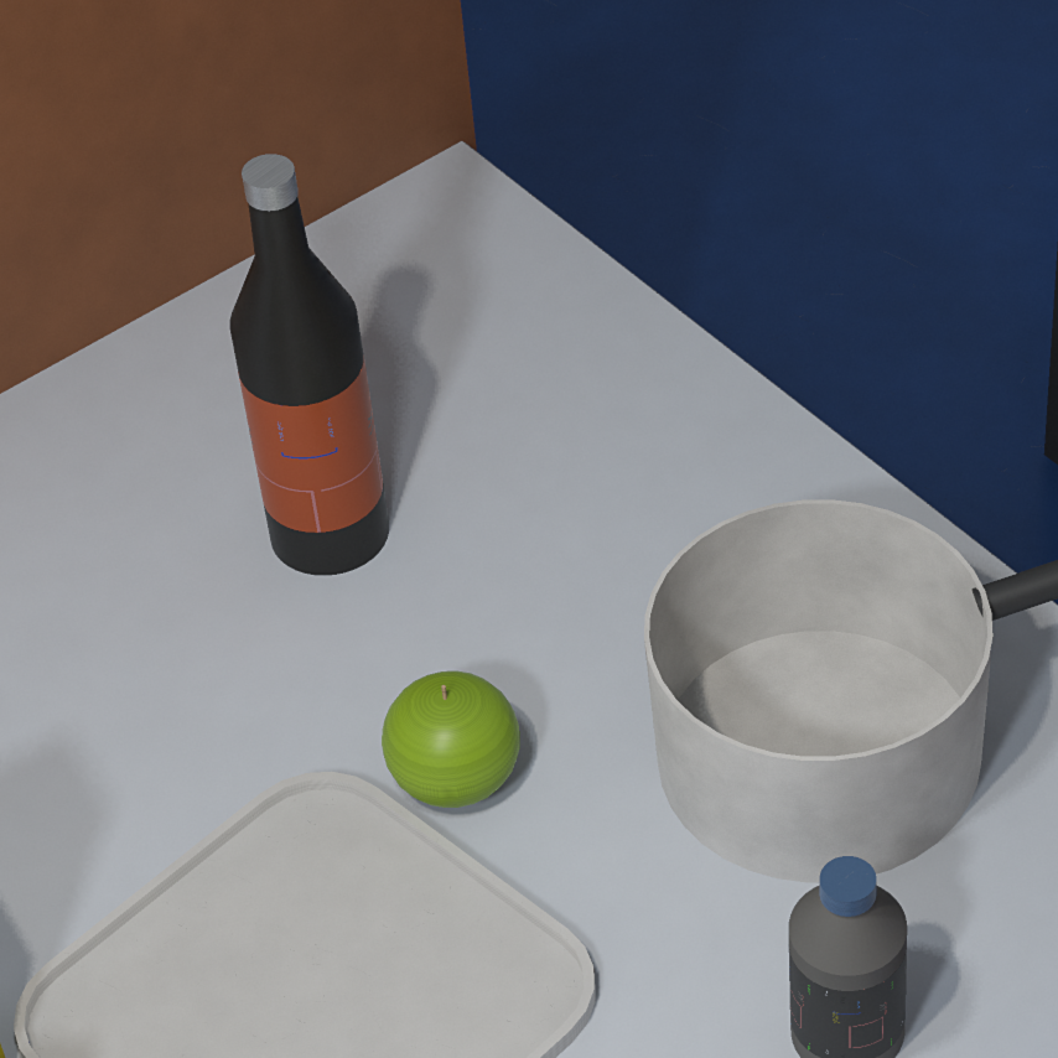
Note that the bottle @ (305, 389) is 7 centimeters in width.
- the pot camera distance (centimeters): 184
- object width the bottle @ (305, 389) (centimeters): 7
